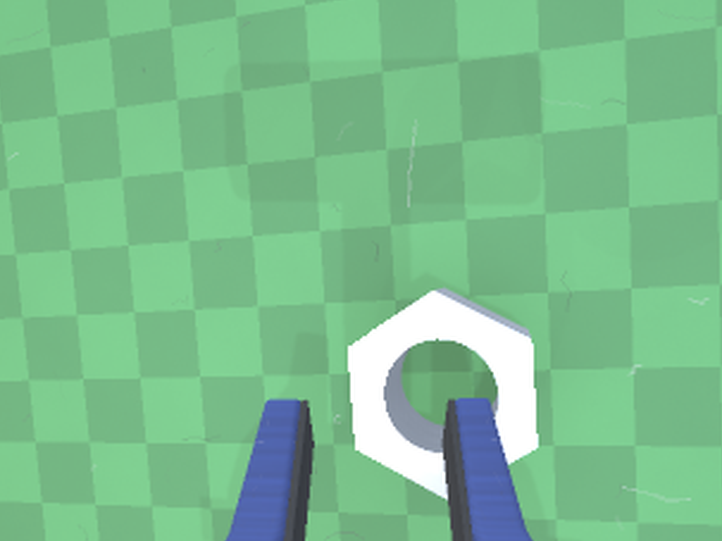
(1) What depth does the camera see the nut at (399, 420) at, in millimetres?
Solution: Approx. 121 mm
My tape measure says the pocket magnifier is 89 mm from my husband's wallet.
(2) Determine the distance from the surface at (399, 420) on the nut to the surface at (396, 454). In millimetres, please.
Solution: Approx. 8 mm
